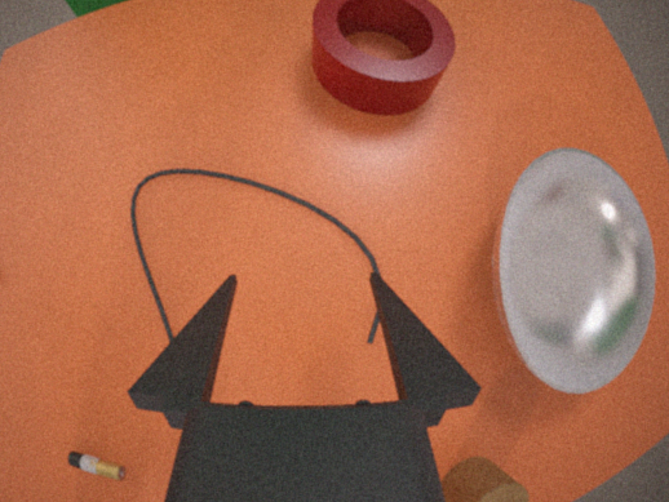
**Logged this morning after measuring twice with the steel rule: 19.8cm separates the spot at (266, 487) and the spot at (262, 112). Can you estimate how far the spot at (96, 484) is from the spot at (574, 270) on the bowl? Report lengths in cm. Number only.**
35.1

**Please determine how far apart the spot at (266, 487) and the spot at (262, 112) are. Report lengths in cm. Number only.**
19.8

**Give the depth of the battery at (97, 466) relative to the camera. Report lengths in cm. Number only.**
14.8

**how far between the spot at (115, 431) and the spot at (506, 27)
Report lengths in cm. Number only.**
42.4

